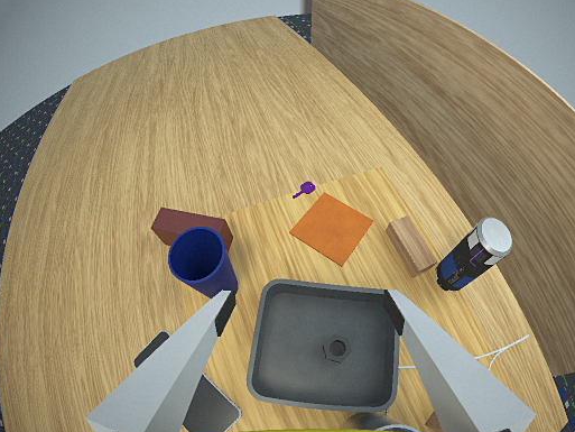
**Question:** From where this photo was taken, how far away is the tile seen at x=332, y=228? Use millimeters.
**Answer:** 412 mm

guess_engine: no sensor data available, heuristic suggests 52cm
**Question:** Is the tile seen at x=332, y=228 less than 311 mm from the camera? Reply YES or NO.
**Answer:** NO

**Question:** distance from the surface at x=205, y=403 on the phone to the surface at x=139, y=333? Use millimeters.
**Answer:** 142 mm

